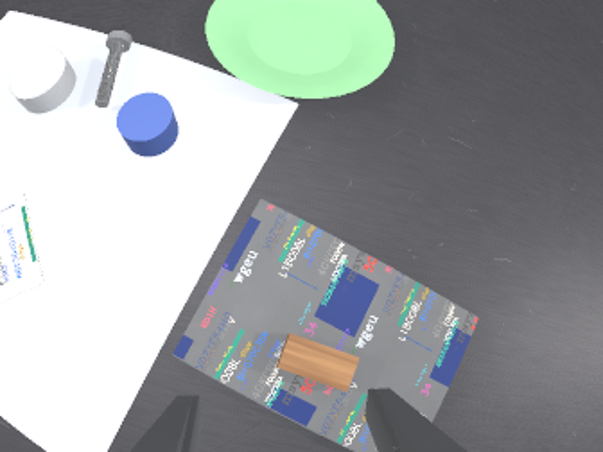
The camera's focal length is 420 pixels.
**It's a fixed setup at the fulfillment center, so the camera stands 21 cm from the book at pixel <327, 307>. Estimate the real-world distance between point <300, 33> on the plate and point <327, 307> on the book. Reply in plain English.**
I get 18.5 cm.

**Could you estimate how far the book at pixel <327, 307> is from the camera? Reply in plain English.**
You said it's 21 cm.

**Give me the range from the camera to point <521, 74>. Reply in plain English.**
28.6 cm from the camera.

